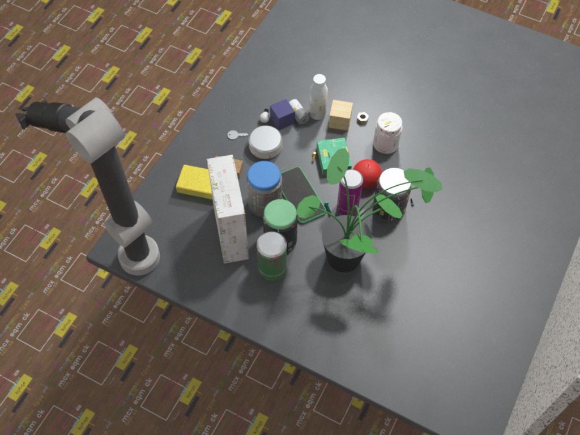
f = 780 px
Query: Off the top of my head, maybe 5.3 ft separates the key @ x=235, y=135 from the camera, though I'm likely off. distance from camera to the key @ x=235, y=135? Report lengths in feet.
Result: 6.6 ft
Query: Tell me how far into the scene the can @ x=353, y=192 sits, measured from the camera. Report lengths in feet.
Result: 5.9 ft
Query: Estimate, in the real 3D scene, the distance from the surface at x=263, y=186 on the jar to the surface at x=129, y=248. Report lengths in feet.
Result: 1.1 ft
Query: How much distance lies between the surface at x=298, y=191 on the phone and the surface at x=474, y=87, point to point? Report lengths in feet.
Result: 1.9 ft
